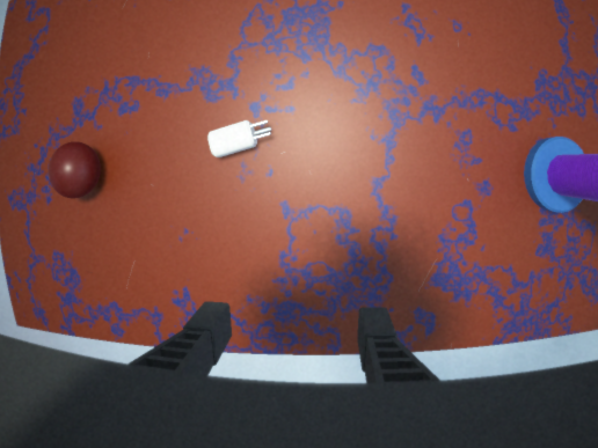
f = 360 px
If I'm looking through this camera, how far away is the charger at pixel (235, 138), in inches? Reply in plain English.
Looks like 14 inches.
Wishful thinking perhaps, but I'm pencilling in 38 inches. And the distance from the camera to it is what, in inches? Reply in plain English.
The charger at pixel (235, 138) sits about 14 inches away.
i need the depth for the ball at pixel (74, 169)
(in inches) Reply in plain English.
I'd estimate 13.6 inches.
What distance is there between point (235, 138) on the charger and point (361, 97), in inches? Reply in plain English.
I'd say 5.4 inches.
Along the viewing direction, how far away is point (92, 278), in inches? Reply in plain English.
Around 16.8 inches.
